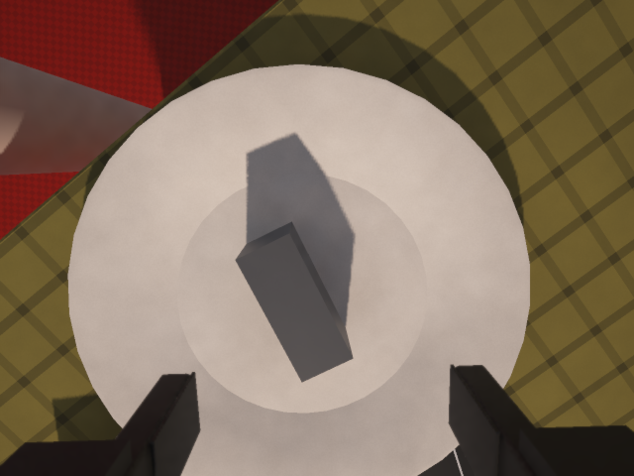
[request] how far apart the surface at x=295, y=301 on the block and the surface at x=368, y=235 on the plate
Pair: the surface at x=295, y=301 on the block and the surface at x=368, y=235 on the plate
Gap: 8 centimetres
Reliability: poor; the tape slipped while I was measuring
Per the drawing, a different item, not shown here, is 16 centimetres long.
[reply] Roughly 6 centimetres.
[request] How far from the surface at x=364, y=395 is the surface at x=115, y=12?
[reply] Roughly 91 centimetres.
